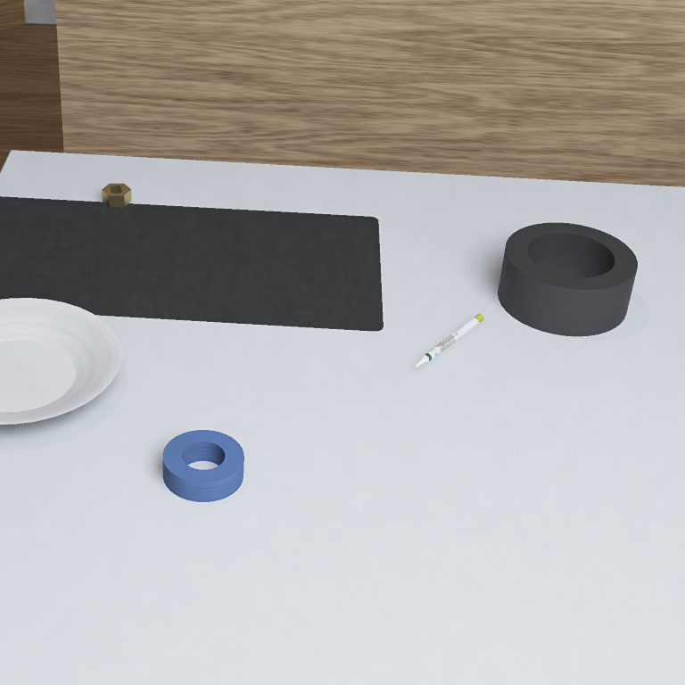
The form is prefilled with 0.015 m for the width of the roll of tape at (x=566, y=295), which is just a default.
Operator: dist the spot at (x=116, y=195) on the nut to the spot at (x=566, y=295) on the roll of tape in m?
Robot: About 0.451 m
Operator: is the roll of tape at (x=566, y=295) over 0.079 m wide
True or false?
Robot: True
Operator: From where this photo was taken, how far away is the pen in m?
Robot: About 1.105 m
